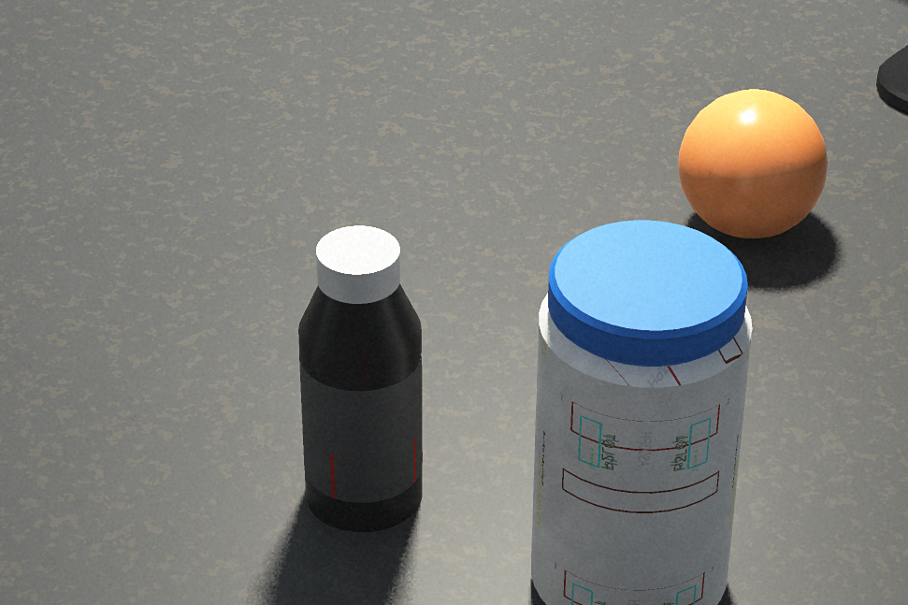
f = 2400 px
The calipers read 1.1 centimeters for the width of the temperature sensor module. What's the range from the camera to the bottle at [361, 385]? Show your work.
Actual size ≈ 4.4 cm
Endpoints: (301, 379), (421, 378)
Apparent size = sqrt((421 - 301)^2 + (379 - 378)^2) = 120 px
Depth = focal length * actual size / apparent size = 2400 * 4.4 / 120 = 88.0 cm
